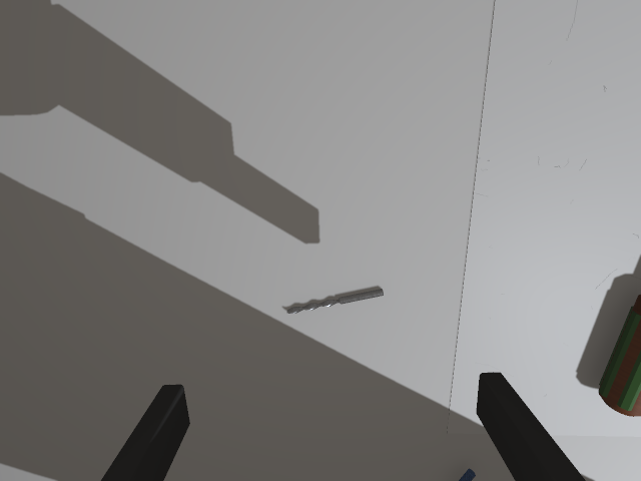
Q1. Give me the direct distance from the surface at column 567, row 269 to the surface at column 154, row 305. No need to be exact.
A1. 21 cm

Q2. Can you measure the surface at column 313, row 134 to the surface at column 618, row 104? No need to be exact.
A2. 13 cm

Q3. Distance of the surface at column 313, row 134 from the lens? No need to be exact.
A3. 16 cm

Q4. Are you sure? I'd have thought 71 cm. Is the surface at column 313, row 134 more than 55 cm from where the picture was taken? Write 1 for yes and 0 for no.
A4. 0

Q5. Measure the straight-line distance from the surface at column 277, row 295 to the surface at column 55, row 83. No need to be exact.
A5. 14 cm

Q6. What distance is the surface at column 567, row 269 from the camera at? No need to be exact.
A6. 18 cm

